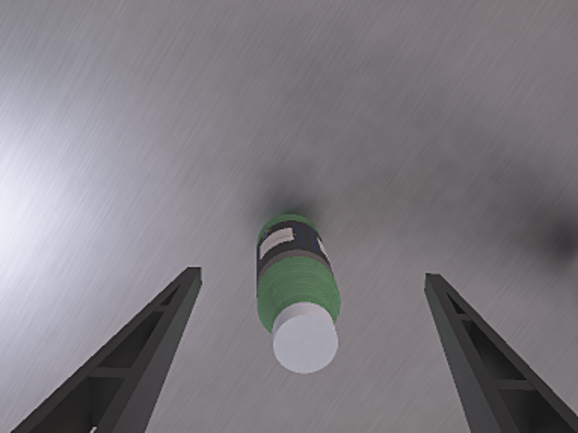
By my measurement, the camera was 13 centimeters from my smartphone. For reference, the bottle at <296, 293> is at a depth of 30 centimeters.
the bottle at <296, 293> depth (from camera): 30 centimeters.
